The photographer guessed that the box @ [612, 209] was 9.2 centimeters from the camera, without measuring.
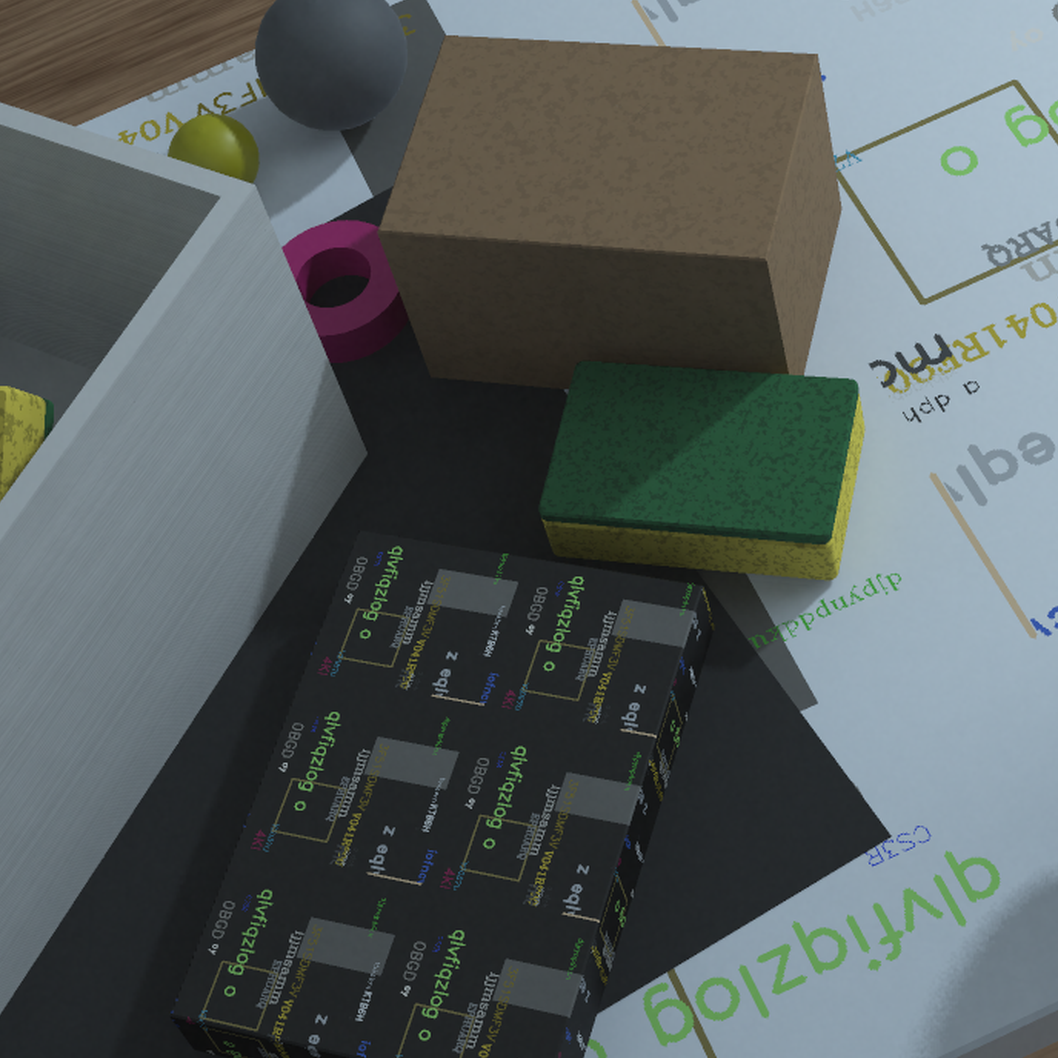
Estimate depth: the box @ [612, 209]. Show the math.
Actual span ≈ 18.6 cm
Opposite edges: (386, 205), (836, 228)
Span in the image = √((836 − 386)² + (228 − 205)²) = 451 px
Focal length ≈ 2760 px
Depth = focal length × actual span / span in the image = 2760 × 18.6 / 451 = 113.8 cm
